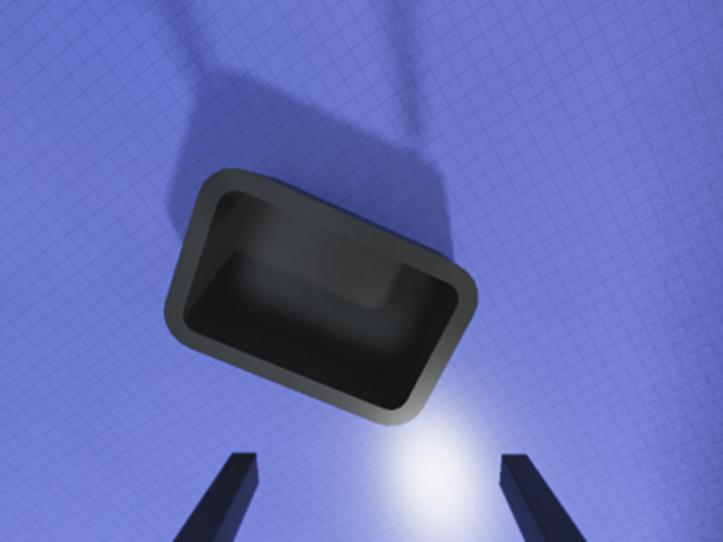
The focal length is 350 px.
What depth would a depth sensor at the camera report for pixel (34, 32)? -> 16 centimetres
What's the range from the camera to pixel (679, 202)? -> 16.1 centimetres
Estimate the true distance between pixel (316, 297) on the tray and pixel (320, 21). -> 12.1 centimetres
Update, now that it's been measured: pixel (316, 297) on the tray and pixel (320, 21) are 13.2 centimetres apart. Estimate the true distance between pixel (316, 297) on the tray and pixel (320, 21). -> 13.2 centimetres
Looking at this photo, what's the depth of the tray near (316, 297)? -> 18.9 centimetres
